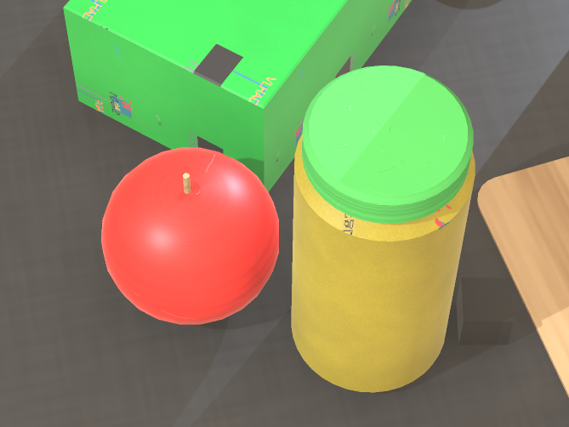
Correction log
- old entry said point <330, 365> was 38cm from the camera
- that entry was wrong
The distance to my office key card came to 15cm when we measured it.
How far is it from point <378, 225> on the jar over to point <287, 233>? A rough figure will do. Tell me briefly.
About 14cm, straight-line.

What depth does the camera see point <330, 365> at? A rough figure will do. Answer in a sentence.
The depth is 62cm.

